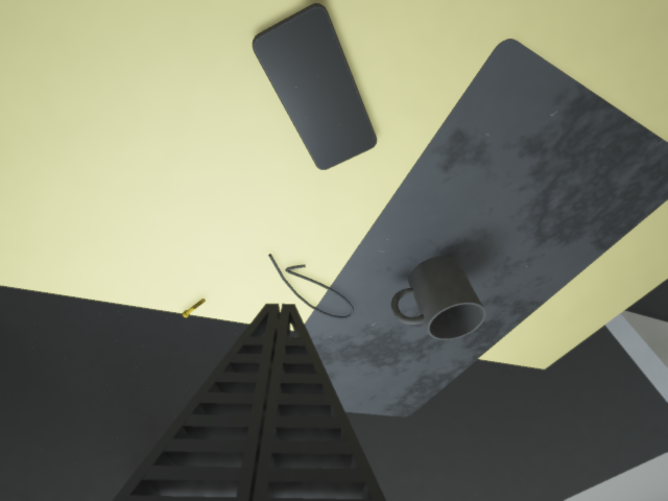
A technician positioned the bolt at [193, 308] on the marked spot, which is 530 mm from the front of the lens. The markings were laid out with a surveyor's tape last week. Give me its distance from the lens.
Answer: 530 mm
